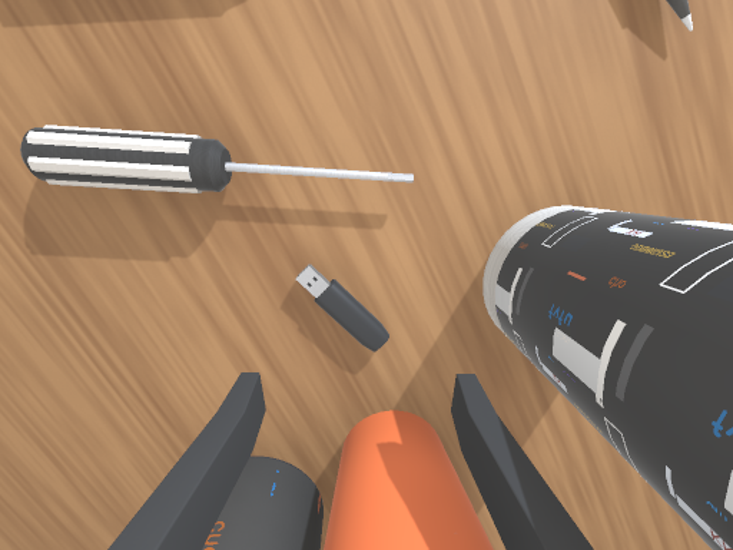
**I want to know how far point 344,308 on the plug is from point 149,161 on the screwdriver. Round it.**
9cm

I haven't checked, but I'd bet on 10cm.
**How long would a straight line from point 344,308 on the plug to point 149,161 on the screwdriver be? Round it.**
9cm

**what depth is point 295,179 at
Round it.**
15cm

